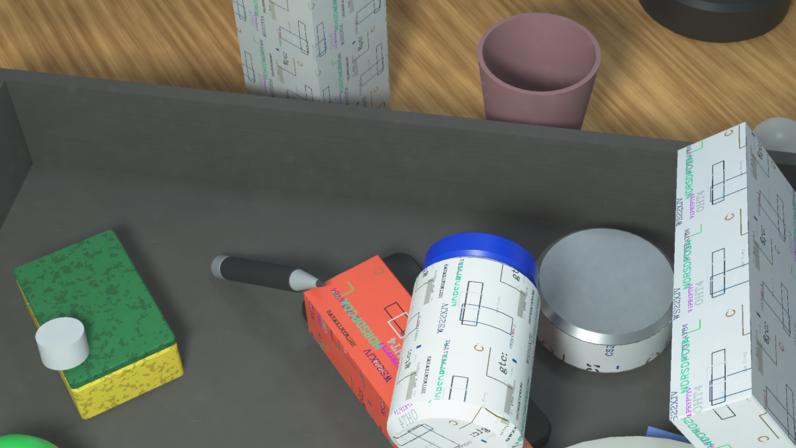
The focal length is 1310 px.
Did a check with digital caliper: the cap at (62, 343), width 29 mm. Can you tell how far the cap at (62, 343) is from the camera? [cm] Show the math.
True span ≈ 2.9 cm (from the question)
Edge pixels: (39, 349), (86, 337)
Apparent span = √((86 - 39)² + (349 - 337)²) = 49 px
Distance from the camera = focal length × true span / apparent span = 1310 × 2.9 / 49 = 77.5 cm
